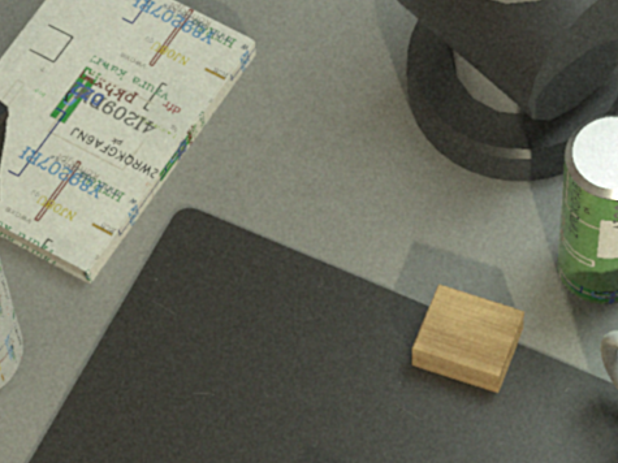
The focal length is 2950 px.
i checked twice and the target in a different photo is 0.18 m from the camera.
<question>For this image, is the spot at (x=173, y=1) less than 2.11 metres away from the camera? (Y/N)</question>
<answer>Y</answer>
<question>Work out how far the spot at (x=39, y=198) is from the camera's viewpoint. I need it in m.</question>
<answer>Approximately 1.74 metres</answer>
